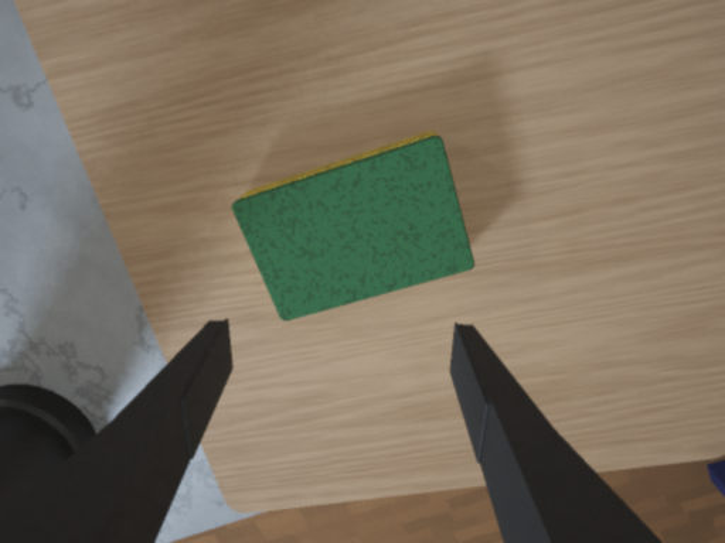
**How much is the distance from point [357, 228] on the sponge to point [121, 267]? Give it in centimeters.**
15.3

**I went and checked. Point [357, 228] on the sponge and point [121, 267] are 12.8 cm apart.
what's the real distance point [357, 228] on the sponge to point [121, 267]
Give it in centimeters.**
12.8

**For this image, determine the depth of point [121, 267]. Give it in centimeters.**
24.1

